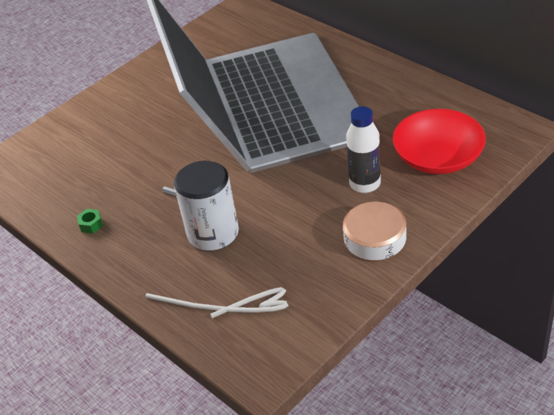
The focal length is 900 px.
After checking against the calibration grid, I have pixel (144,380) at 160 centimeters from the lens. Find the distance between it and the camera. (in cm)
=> 160
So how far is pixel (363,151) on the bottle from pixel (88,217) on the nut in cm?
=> 35
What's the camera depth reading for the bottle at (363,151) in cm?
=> 106
